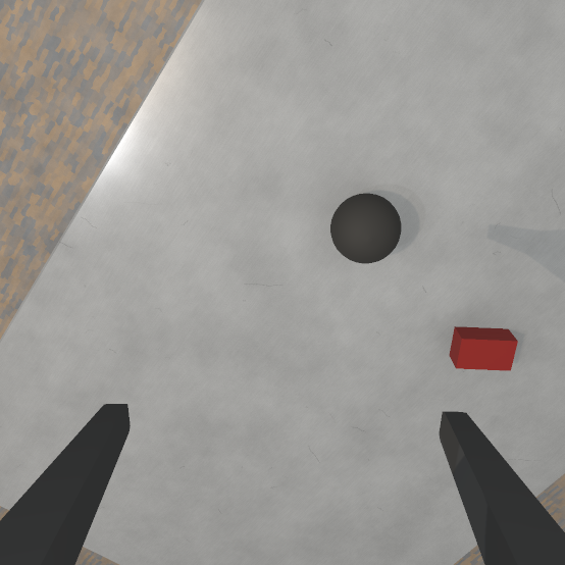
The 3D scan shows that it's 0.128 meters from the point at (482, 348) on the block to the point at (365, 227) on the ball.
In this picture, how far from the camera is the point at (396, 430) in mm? 407
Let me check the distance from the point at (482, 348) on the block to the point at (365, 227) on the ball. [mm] 128
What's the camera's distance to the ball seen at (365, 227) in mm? 301
